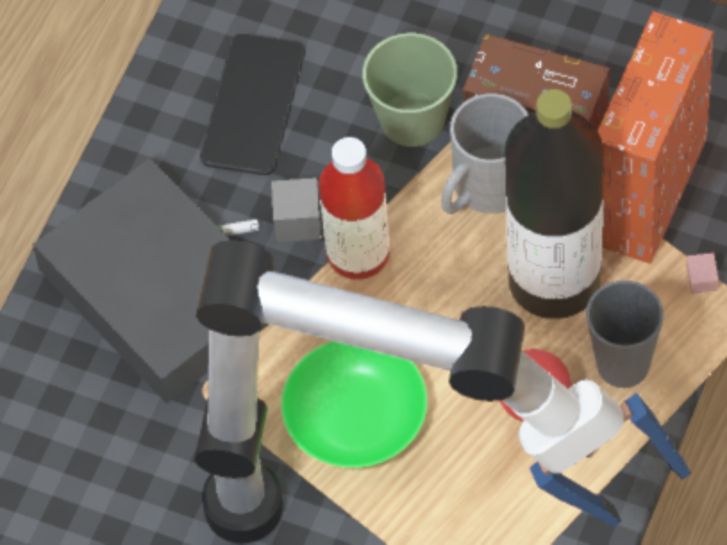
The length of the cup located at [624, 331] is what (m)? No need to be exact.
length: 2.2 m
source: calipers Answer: That 2.2 m doesn't fit this picture. I'd estimate 0.1 m.
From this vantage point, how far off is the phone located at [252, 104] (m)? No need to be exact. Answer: 3.6 m
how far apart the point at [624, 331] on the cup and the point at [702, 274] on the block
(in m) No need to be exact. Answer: 0.1 m
